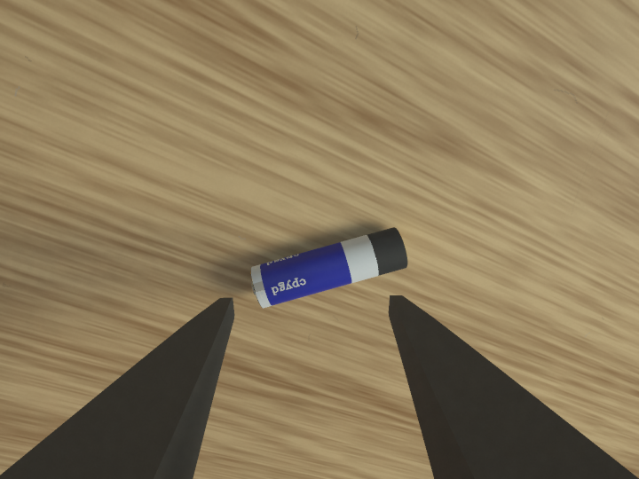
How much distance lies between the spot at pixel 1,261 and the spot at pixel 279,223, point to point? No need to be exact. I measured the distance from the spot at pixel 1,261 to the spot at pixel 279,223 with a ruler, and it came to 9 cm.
9 cm
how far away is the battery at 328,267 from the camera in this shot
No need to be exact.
roughly 12 cm
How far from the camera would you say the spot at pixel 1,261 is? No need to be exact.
roughly 12 cm
